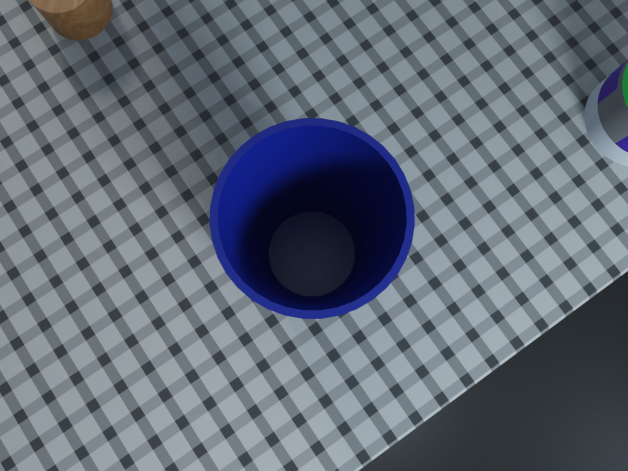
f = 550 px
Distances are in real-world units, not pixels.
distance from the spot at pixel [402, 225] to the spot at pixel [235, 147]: 14 cm
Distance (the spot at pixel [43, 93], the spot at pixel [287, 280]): 18 cm
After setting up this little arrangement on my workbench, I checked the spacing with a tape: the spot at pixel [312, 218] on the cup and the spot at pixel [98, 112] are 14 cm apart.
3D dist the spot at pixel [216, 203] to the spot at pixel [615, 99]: 22 cm
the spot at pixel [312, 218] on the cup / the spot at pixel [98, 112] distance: 14 cm
